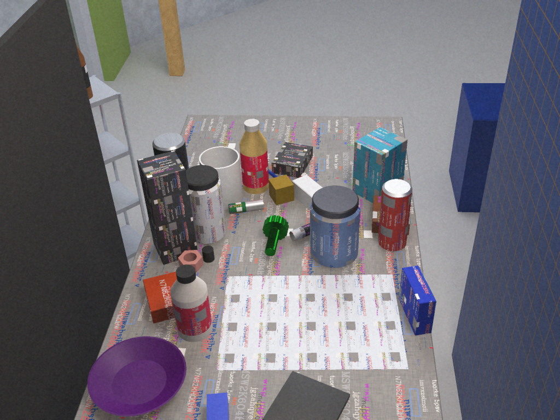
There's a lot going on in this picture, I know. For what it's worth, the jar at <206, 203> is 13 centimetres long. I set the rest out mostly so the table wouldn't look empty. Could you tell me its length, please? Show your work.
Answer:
True size ≈ 13.0 cm (your figure)
So the length is 13.0 cm.
